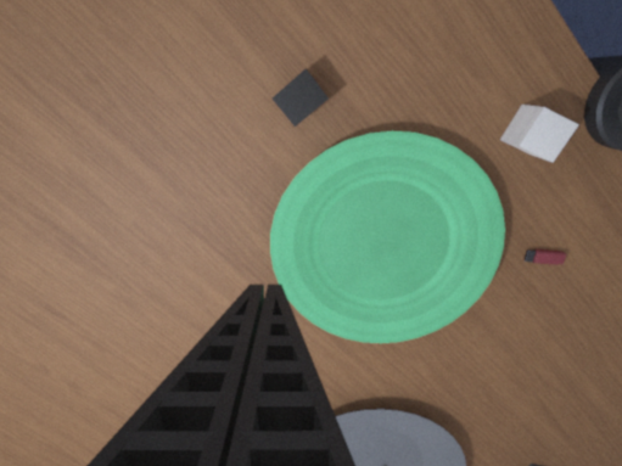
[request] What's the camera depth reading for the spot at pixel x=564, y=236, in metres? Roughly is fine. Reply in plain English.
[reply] I'd say 0.4 meters.
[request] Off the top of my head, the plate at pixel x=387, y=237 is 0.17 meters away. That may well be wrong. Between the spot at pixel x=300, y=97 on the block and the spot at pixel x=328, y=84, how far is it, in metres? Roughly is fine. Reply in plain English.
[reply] It comes to 0.04 meters.
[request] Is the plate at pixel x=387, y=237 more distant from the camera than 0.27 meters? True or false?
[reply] True
